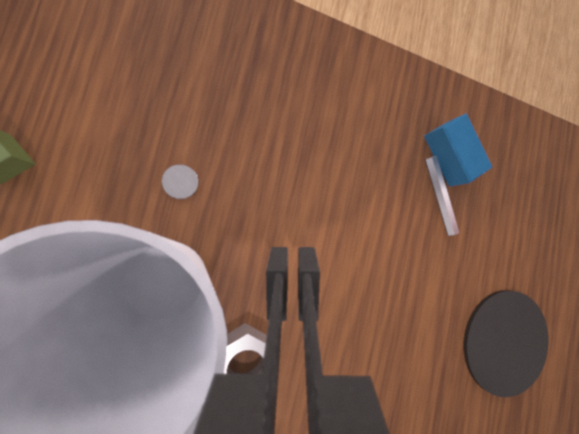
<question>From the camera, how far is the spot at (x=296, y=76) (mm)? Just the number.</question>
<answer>210</answer>
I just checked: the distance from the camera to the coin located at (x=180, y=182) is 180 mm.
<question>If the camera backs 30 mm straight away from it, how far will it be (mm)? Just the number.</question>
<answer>210</answer>
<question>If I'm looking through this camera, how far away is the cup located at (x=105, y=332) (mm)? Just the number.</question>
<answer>136</answer>
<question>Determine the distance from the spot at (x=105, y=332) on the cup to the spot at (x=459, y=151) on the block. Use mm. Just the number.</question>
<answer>256</answer>
